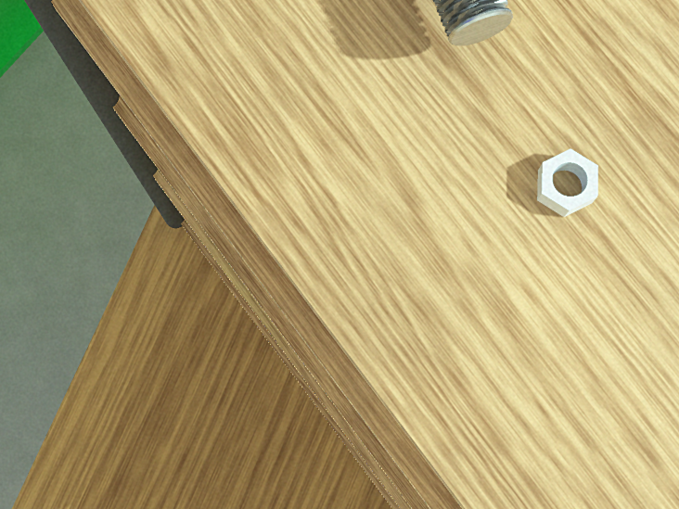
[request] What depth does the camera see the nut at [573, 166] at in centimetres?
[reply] approx. 34.4 centimeters
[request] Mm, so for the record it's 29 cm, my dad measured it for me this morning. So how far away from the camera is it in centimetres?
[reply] 29 centimeters
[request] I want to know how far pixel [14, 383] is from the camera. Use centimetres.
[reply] approx. 145.3 centimeters
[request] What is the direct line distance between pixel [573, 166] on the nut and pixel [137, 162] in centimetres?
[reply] approx. 38.4 centimeters
